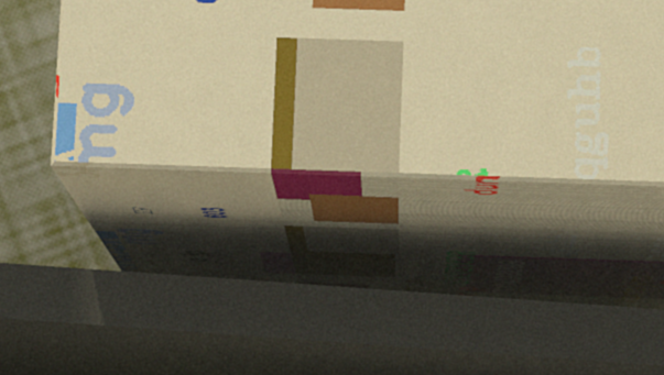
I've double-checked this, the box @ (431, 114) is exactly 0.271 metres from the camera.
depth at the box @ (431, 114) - 0.271 metres
